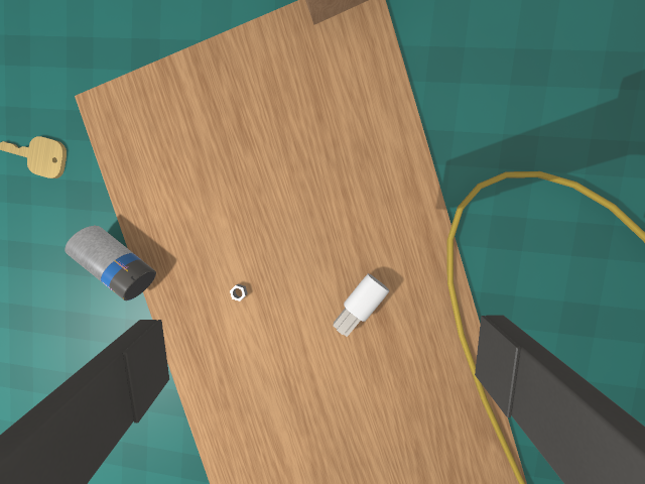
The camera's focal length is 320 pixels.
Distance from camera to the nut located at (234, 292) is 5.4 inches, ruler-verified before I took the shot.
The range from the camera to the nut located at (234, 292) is 5.4 inches.
